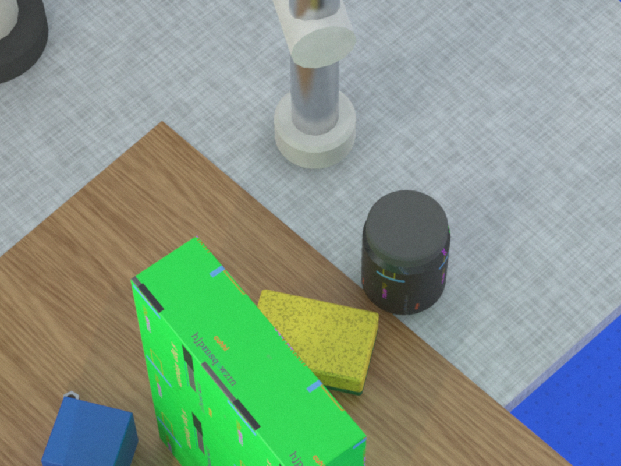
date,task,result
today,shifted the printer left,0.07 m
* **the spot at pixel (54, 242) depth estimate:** 1.71 m
